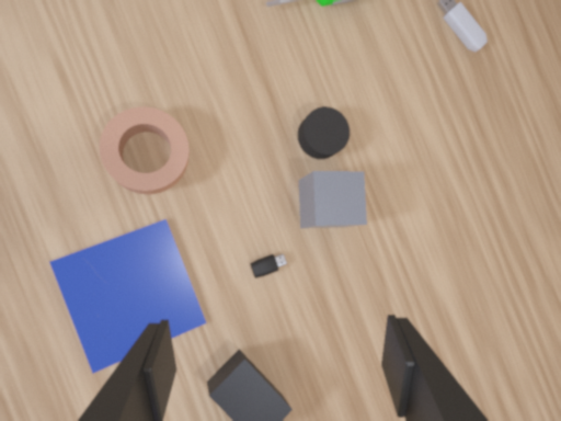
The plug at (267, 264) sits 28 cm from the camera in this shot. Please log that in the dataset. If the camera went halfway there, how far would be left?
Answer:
Going by the figure you gave, it's 14 cm.
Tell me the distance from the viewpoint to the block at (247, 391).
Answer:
25 cm from the camera.
